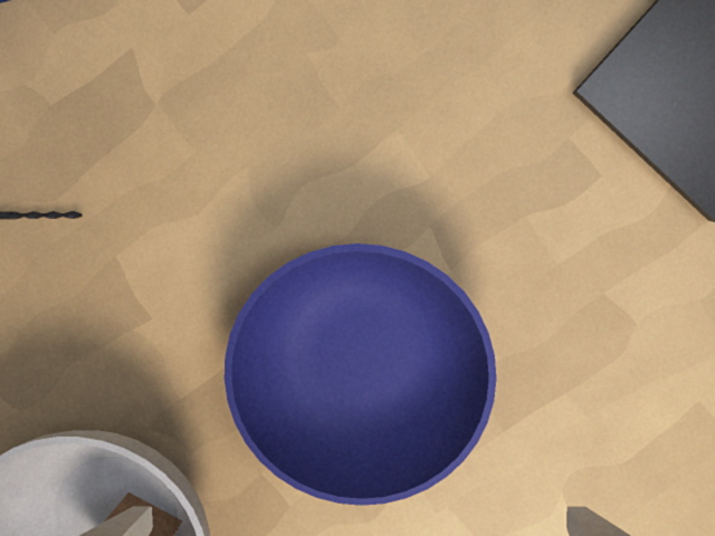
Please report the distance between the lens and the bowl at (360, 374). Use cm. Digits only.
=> 28.8
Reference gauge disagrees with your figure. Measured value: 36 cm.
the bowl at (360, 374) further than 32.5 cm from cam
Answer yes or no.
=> Yes.
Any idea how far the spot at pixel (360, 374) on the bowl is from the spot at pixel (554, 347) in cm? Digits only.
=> 10.8
